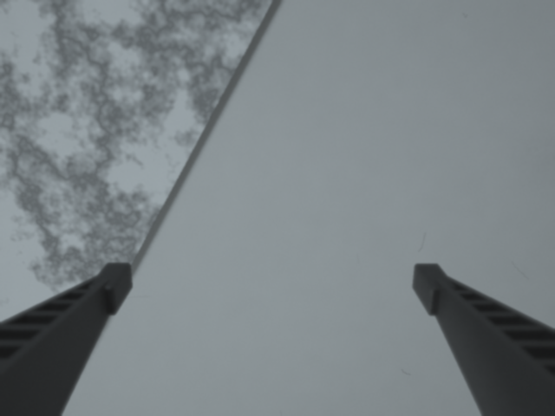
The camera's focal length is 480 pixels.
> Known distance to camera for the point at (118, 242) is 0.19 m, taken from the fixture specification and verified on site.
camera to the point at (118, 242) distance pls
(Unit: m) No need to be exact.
0.19 m, going by the figure you gave.
